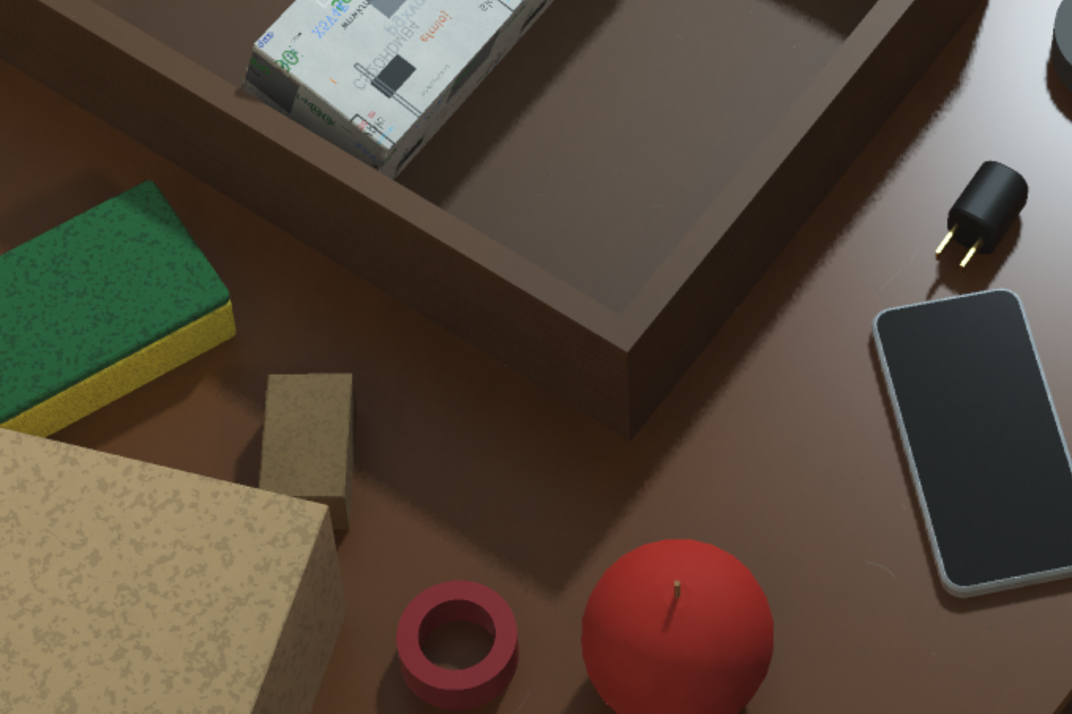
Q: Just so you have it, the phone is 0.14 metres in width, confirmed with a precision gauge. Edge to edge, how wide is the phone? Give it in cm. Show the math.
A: Physical span = 14.0 cm (your figure)
Answer: 14.0 cm
